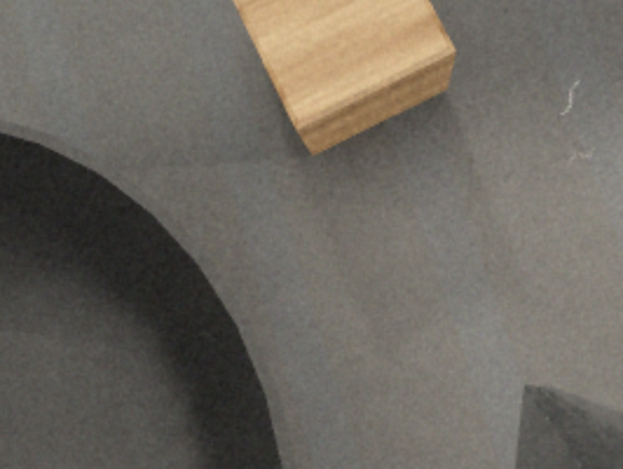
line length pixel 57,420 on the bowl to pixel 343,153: 118 mm
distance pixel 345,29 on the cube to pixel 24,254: 115 mm
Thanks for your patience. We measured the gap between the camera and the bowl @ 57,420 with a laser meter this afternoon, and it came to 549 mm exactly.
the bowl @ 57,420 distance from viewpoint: 549 mm
